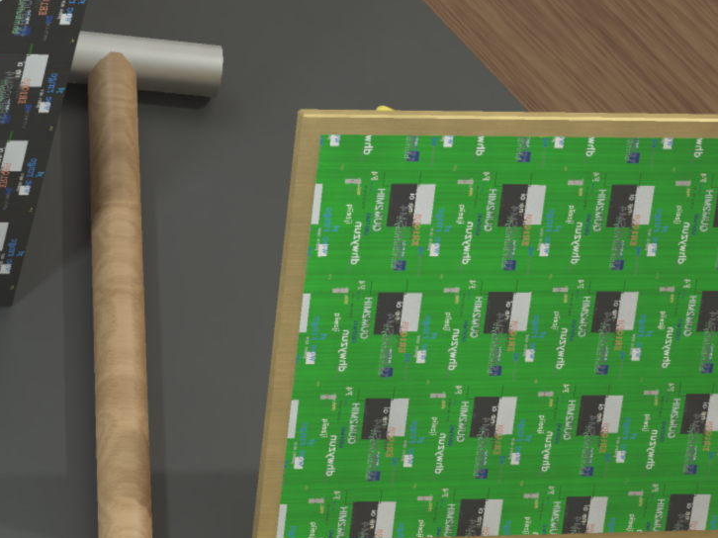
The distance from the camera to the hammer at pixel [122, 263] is 1.62 m.
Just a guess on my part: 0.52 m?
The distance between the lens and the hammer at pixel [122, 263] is 1.62 m.
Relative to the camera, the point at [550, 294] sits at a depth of 1.53 m.
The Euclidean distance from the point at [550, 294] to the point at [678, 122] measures 0.1 m.
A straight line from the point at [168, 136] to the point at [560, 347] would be 0.27 m long.
